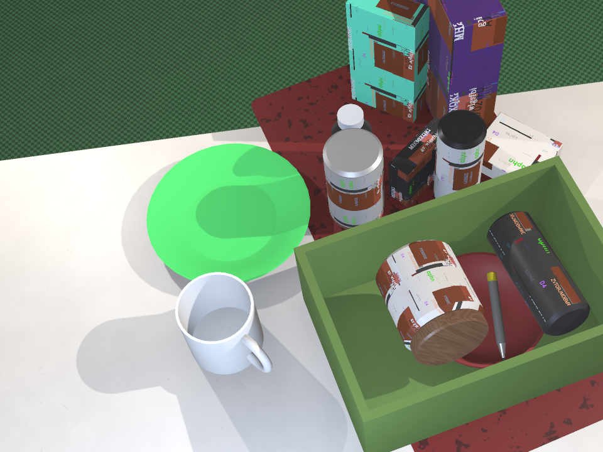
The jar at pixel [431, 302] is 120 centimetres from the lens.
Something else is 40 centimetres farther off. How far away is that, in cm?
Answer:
160 centimetres.
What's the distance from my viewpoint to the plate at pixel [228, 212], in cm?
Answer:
148.6 centimetres.
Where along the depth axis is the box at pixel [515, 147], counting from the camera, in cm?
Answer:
146.3 centimetres.
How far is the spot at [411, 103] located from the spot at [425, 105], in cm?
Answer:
6.5 centimetres.
